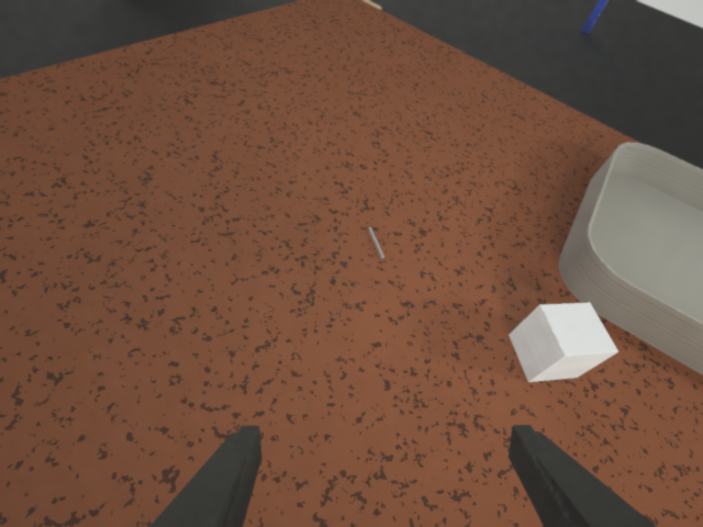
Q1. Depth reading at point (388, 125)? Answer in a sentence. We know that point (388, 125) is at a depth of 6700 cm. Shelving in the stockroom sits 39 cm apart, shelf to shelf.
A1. 6700 cm can't be right. It looks like about 45.6 cm.

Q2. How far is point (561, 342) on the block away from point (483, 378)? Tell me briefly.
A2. Just about 5.8 cm.

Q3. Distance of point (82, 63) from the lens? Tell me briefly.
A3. Estimated at 42.6 cm.

